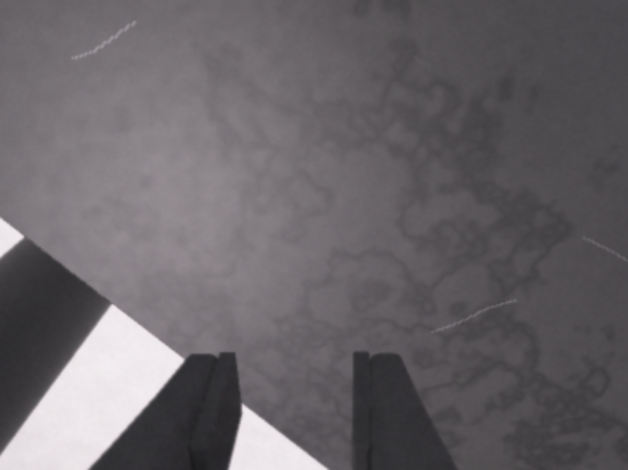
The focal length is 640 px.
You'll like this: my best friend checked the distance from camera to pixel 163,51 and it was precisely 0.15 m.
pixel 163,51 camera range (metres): 0.15
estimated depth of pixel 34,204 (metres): 0.17
